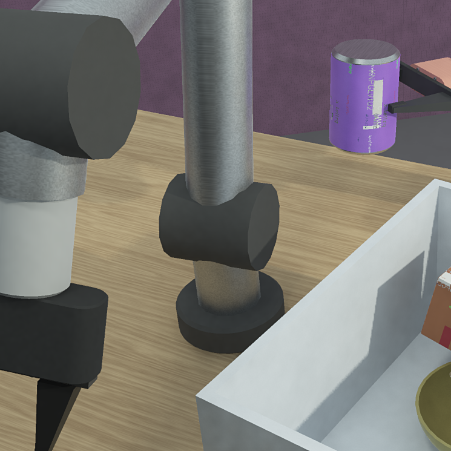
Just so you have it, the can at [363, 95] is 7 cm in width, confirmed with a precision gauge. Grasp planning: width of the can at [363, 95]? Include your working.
Actual size ~ 7.0 cm (your figure)
There's nothing to calculate: the width is 7.0 cm.
